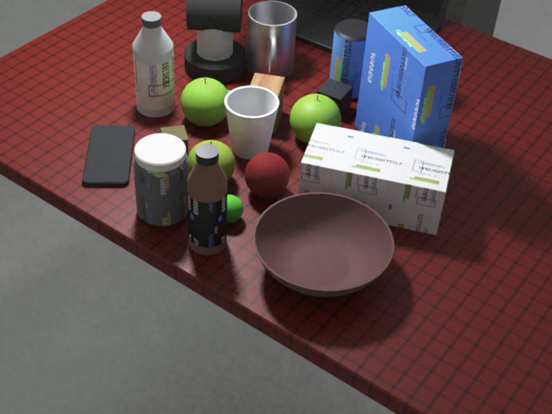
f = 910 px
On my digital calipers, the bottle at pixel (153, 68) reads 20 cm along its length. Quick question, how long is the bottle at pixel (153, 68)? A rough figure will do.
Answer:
20 cm
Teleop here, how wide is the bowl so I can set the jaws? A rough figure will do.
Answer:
about 22 cm
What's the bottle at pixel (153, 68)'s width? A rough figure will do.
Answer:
about 7 cm
